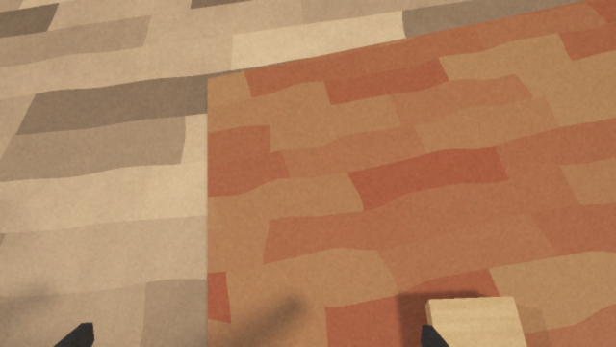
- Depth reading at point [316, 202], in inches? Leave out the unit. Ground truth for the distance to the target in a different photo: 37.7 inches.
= 8.3
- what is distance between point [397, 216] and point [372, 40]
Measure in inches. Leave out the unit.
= 5.3
